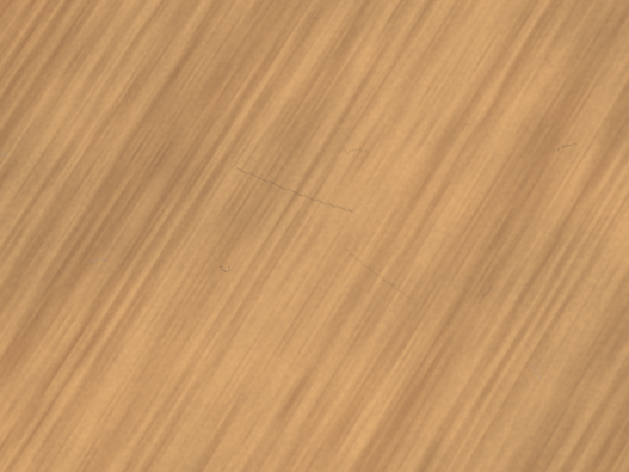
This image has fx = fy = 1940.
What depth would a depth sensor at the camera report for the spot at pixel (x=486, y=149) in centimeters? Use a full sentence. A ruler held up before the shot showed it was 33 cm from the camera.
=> The depth of the spot at pixel (x=486, y=149) is 33 cm.
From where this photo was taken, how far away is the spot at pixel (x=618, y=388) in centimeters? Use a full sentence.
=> The range from the camera to the spot at pixel (x=618, y=388) is 31.3 cm.
